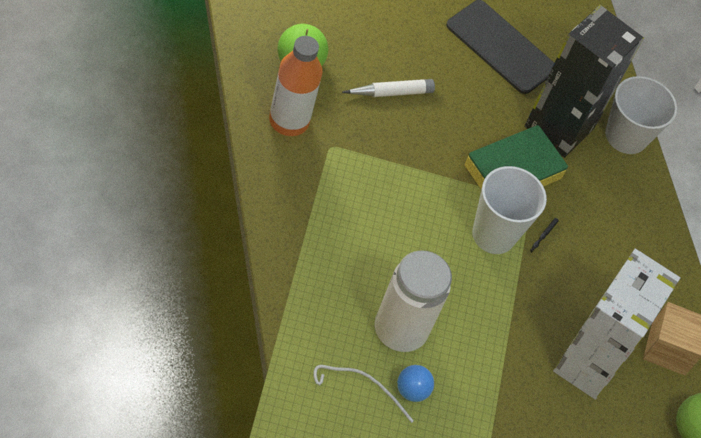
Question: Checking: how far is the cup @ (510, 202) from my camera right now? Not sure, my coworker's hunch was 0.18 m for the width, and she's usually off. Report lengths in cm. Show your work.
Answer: True span ≈ 11.2 cm
Opposite edges: (474, 240), (531, 174)
Apparent span = √((531 - 474)² + (240 - 174)²) = 87 px
Focal length ≈ 1420 px
Distance from the camera = focal length × true span / apparent span = 1420 × 11.2 / 87 = 182.8 cm
